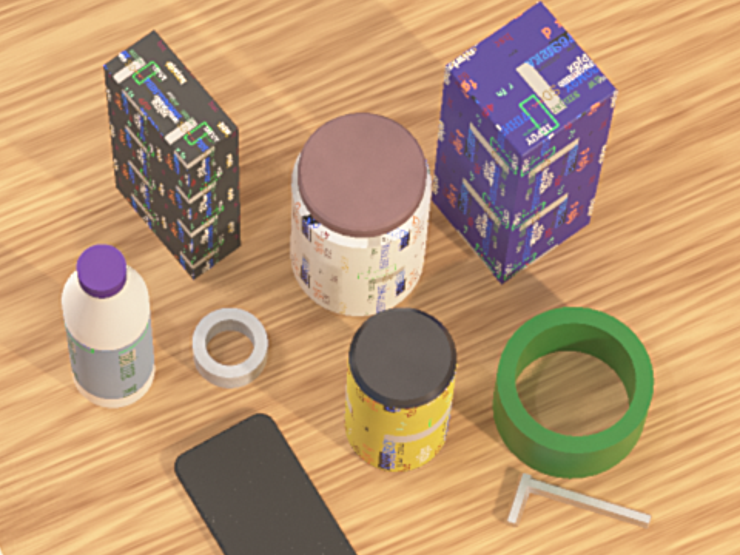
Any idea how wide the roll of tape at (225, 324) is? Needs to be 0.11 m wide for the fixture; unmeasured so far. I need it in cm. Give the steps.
Depth ≈ 222.8 cm
Edge pixels: (193, 348), (265, 348)
Apparent size = 265 − 193 = 72 px
Focal length ≈ 3500 px
True size = depth × apparent size / focal length = 222.8 × 72 / 3500 = 4.6 cm
